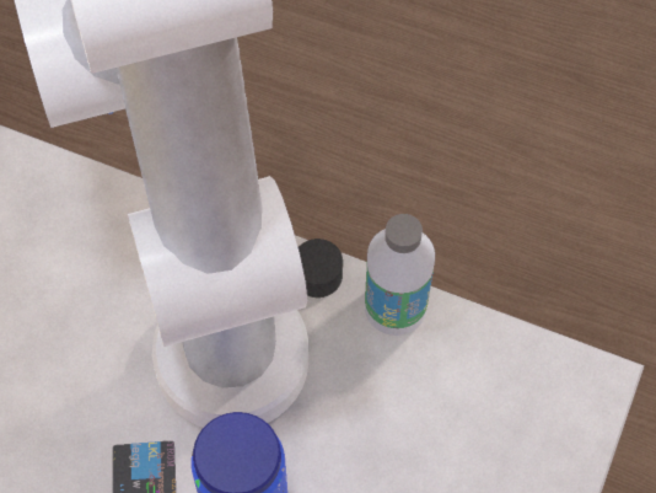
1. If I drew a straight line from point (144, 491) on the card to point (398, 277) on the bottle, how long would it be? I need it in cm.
28.3 centimetres.
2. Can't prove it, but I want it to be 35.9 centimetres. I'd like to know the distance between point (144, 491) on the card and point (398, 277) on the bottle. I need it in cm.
28.3 centimetres.
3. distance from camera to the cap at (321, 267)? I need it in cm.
122.1 centimetres.
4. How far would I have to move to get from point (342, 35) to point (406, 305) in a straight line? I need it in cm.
108.9 centimetres.
